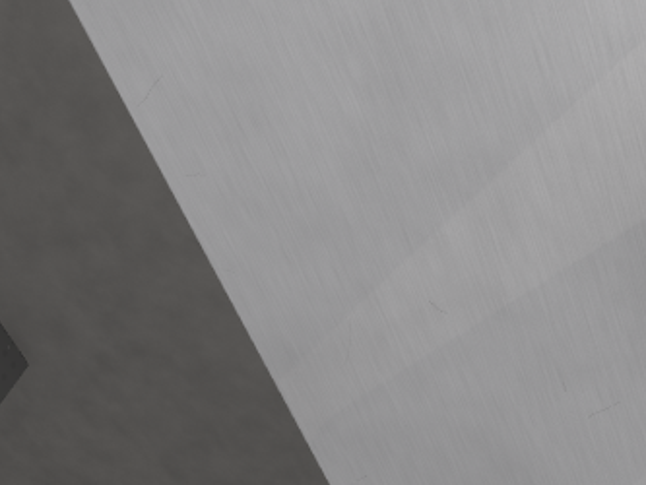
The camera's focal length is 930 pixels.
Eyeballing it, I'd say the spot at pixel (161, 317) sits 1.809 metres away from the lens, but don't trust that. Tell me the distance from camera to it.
The distance between the lens and the spot at pixel (161, 317) is 1.294 metres.
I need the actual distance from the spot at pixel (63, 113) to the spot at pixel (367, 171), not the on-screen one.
The straight-line distance between the spot at pixel (63, 113) and the spot at pixel (367, 171) is 0.923 metres.
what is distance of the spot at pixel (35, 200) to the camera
The camera is separated from the spot at pixel (35, 200) by 1.223 metres.
